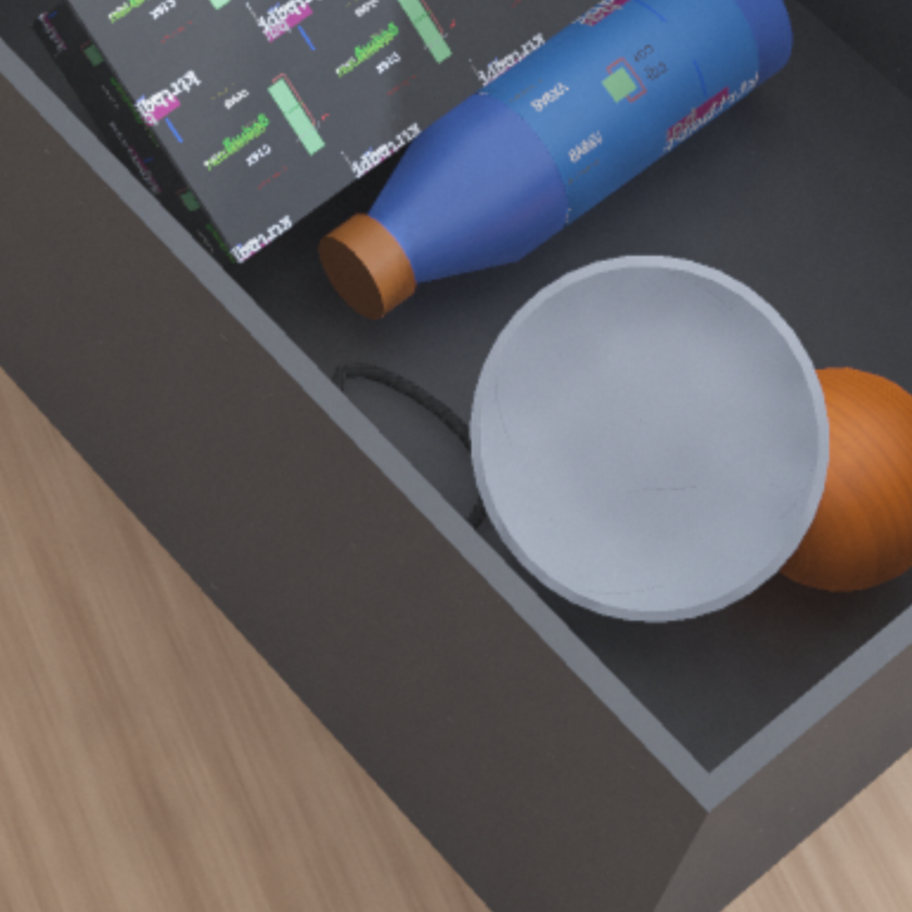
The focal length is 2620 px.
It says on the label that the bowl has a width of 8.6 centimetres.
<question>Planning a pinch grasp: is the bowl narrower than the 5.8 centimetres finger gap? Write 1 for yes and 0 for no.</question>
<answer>0</answer>
